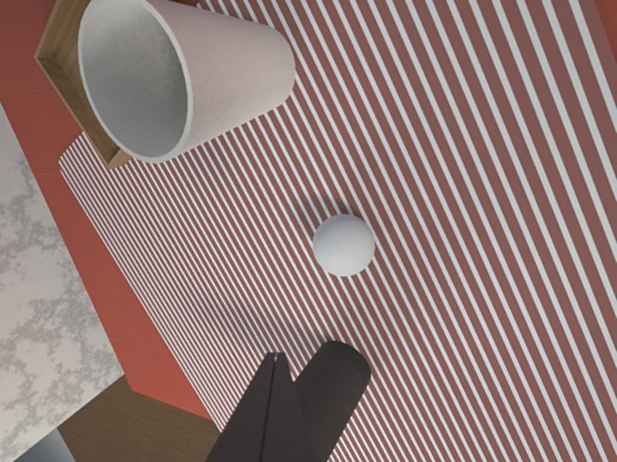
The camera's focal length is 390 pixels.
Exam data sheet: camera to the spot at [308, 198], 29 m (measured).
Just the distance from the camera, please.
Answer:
It looks closer to 29.3 centimeters, so I'd double-check that 29 m.
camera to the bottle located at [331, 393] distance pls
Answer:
29.1 centimeters
